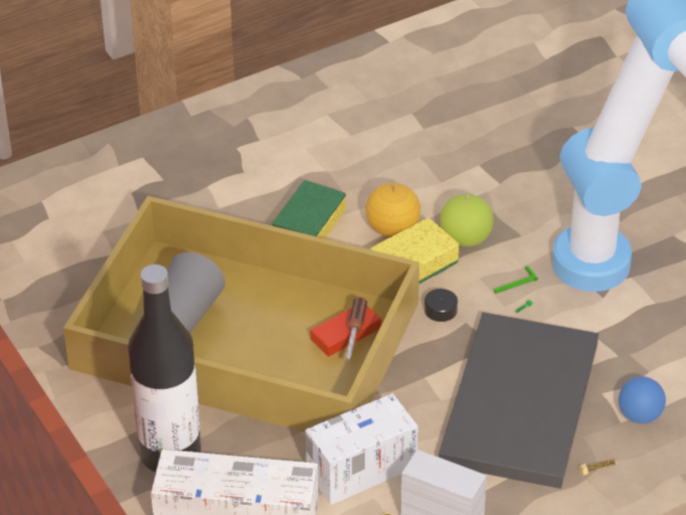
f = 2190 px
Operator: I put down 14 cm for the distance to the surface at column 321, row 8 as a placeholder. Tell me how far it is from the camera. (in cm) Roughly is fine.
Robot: The surface at column 321, row 8 sits about 449 cm away.
